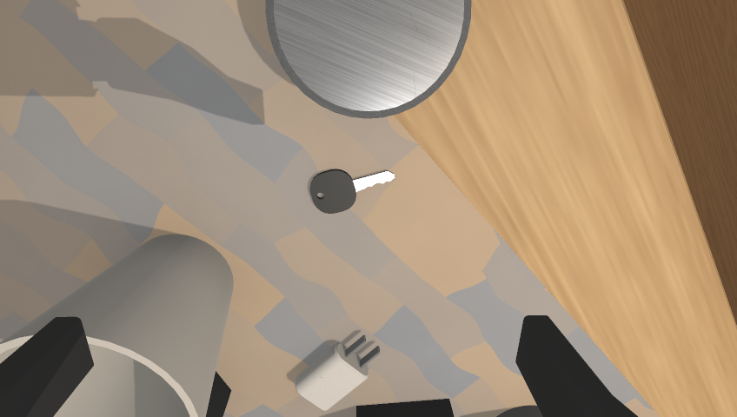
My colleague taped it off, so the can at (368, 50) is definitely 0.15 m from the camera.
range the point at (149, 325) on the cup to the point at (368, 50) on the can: 0.118 m
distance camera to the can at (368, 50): 0.15 m
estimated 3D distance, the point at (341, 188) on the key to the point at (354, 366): 0.098 m
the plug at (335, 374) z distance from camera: 0.227 m
